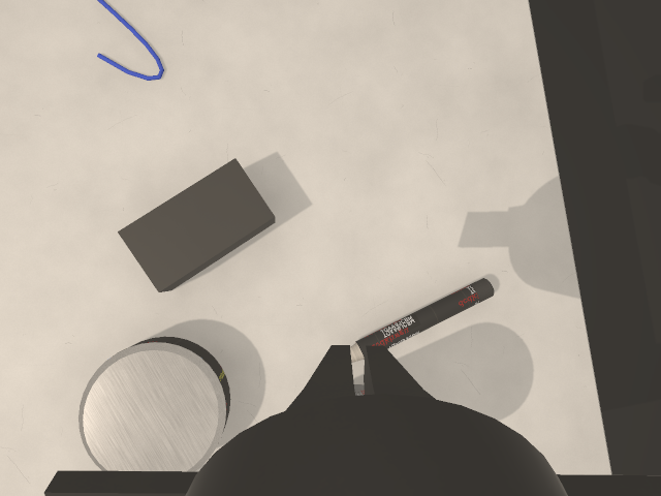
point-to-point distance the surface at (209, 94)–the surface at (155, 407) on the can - 207 millimetres.
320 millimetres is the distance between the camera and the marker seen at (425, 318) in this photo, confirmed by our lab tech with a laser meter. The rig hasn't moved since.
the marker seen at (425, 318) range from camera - 320 millimetres.
